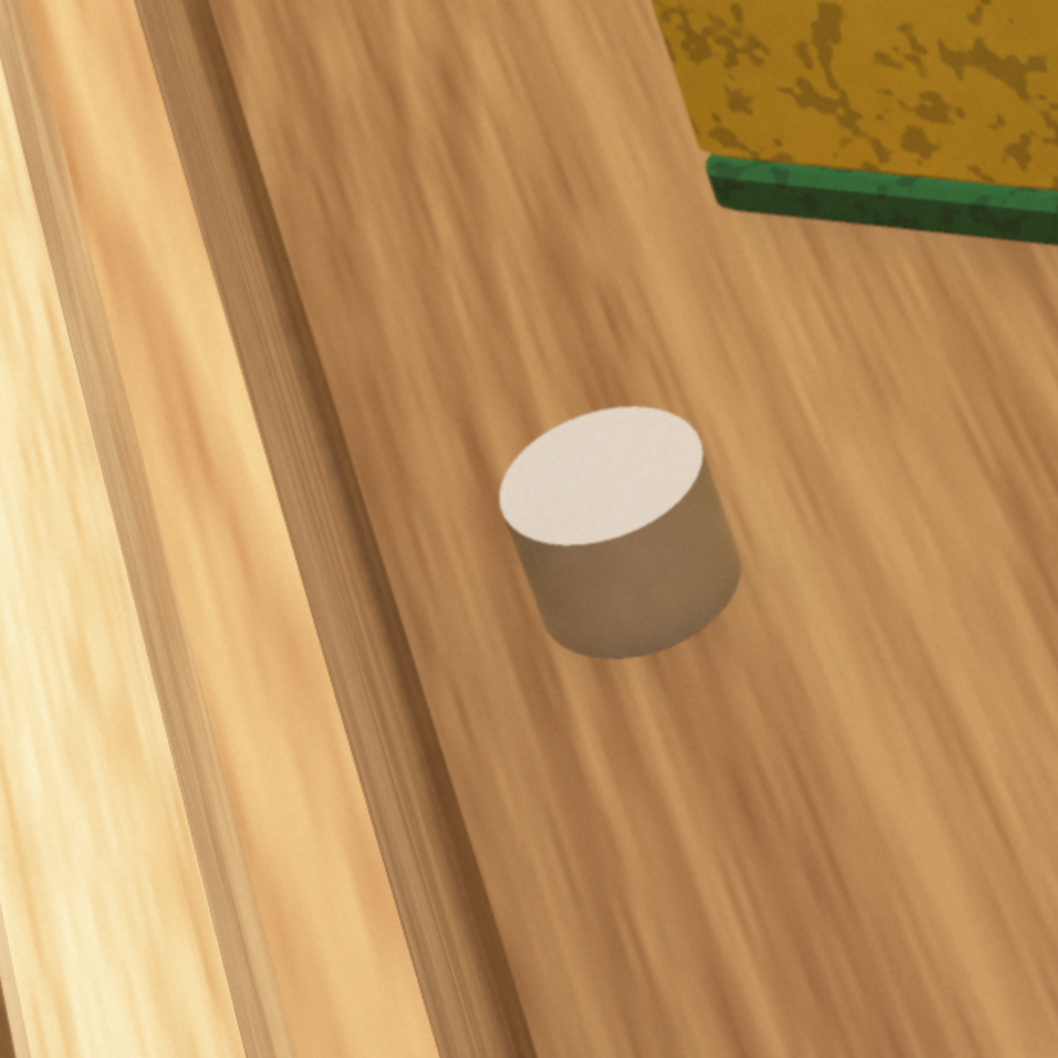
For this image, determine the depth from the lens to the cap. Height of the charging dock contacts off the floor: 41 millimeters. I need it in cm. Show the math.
Real size ≈ 1.9 cm
Edges: (524, 567), (719, 498)
Size in the image = sqrt((719 - 524)^2 + (567 - 498)^2) = 207 px
Focal length ≈ 5580 px
Depth = focal length * real size / size in the image = 5580 * 1.9 / 207 = 51.2 cm
